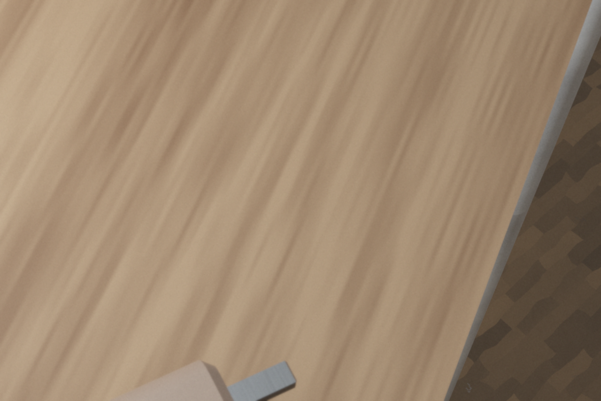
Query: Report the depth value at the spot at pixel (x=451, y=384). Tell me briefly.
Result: Maybe 95.9 centimetres.
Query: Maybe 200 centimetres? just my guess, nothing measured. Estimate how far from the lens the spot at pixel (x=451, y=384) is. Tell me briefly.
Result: Estimated at 95.9 centimetres.
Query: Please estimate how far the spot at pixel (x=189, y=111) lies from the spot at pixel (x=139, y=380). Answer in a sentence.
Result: I'd say 8.1 centimetres.
